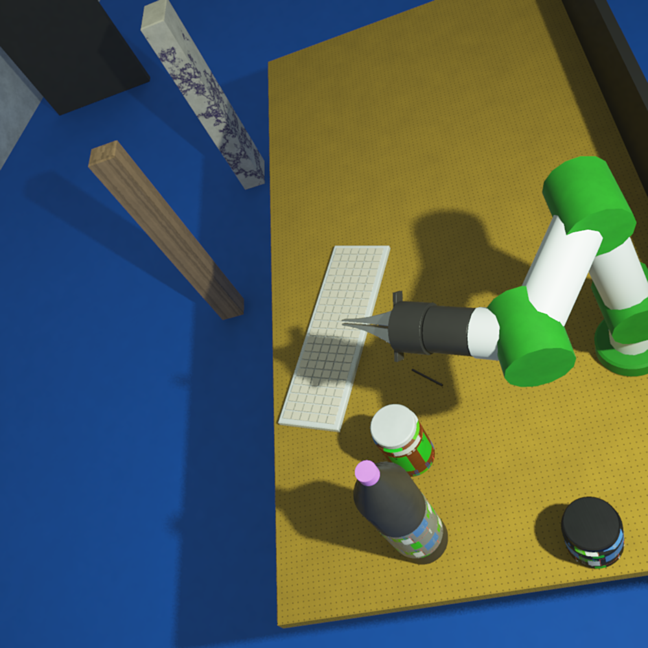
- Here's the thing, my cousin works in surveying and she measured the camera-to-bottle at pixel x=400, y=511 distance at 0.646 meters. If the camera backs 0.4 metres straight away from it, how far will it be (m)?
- 1.046 metres.
